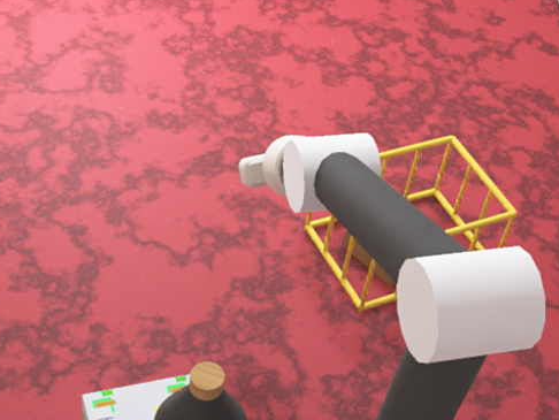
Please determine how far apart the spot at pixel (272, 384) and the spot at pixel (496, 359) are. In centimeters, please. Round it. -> Around 30 cm, point to point.
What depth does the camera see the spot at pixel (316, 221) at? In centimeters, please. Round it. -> About 151 cm from the camera.
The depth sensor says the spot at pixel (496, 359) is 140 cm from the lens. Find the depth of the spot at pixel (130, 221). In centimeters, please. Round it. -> The depth is 149 cm.
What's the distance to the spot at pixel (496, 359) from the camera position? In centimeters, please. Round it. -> The depth is 140 cm.
